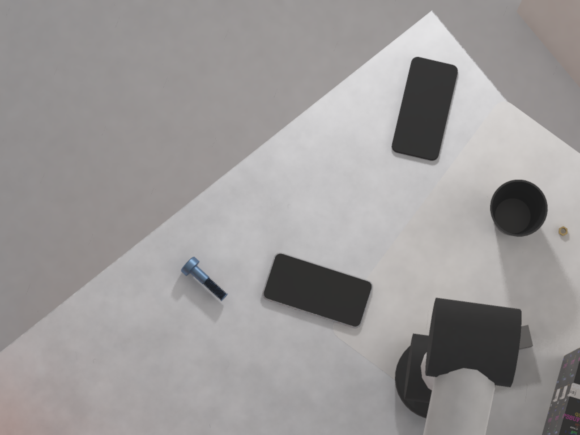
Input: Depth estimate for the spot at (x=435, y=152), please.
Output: 3.23 m.
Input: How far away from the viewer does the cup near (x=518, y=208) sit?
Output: 3.22 m.
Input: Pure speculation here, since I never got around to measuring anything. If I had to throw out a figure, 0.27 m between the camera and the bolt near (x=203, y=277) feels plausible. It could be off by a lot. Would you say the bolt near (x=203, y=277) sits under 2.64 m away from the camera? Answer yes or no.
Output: No.
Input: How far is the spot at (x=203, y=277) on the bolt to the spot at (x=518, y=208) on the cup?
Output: 0.49 m.
